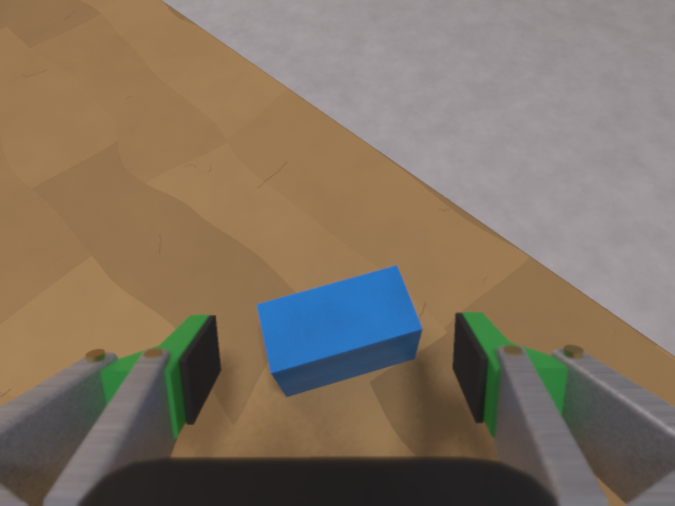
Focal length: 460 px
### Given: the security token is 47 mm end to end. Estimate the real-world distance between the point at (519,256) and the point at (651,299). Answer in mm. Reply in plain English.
My estimate is 816 mm.

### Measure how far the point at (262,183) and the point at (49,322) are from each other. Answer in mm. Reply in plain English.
Approximately 130 mm.

